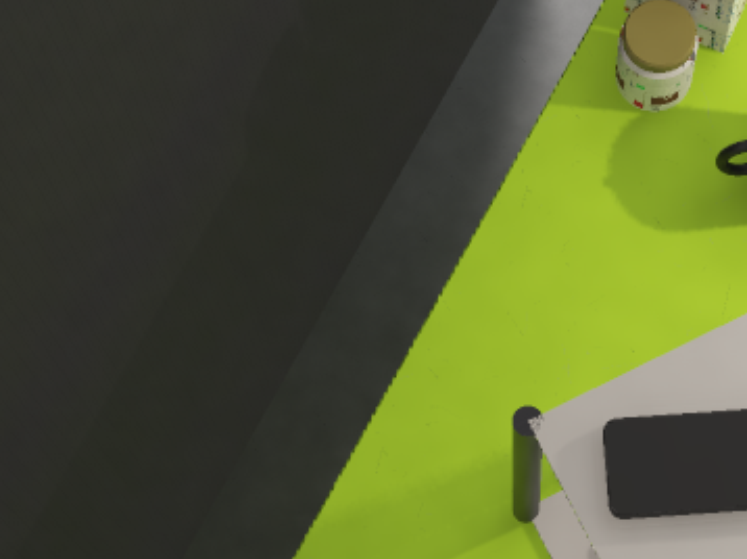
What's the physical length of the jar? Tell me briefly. The longest visible dimension of the jar is 0.1m.
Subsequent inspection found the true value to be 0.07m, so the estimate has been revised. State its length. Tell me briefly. The true length of the jar, not its pixel size, is 0.07m.
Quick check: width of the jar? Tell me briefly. The width of the jar is 0.05m.
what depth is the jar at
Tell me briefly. The depth of the jar is 1.44m.
